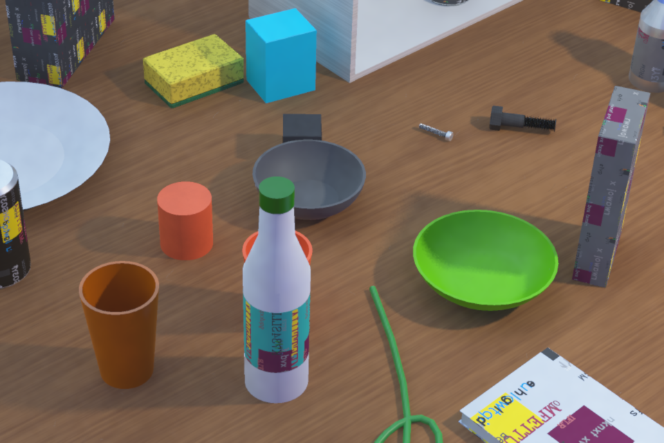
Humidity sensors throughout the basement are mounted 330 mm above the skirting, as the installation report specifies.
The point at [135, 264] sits 1268 mm from the camera.
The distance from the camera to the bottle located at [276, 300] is 1200 mm.
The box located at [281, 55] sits 1623 mm from the camera.
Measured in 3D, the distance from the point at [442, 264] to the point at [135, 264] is 336 mm.
